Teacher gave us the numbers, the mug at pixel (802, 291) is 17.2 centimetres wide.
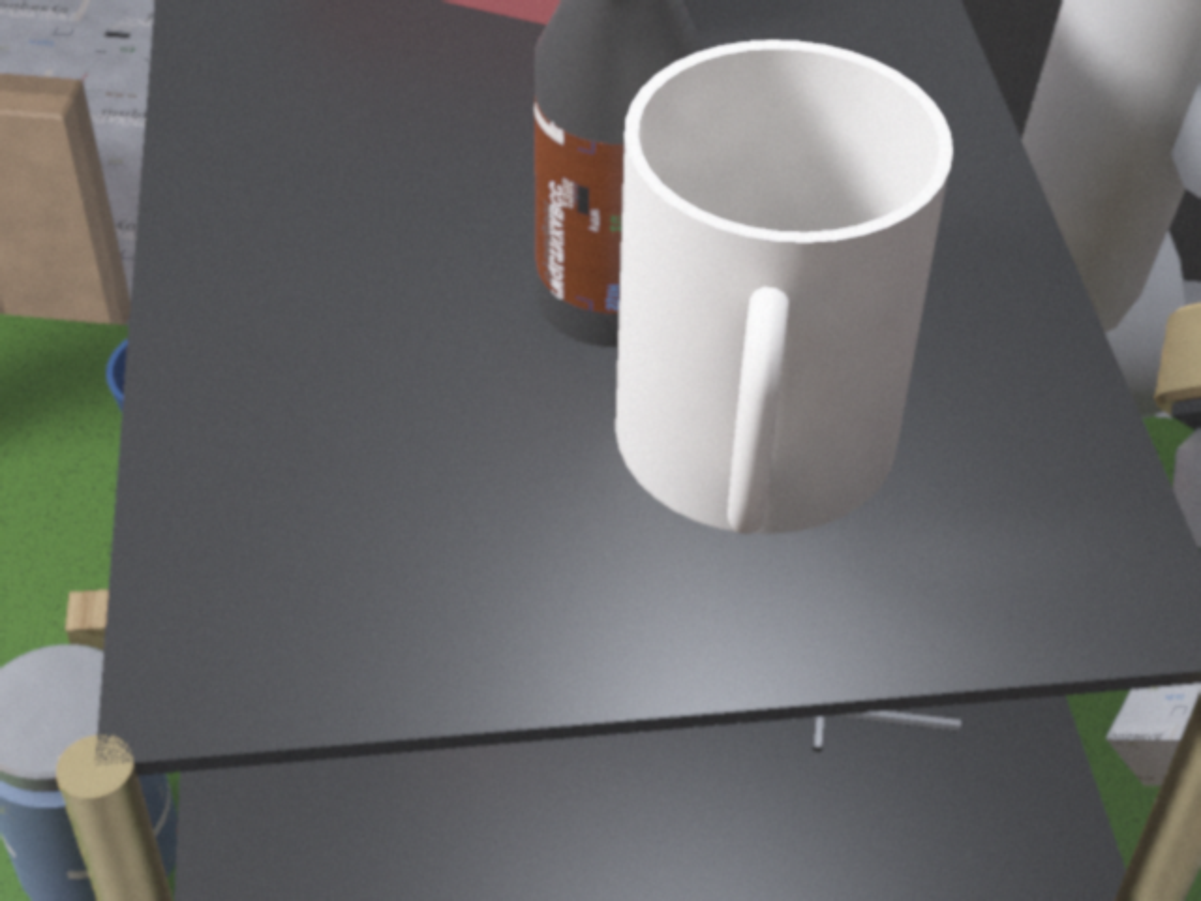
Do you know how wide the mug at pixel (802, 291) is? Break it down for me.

Real size = 17.2 cm (given)
Answer: 17.2 cm
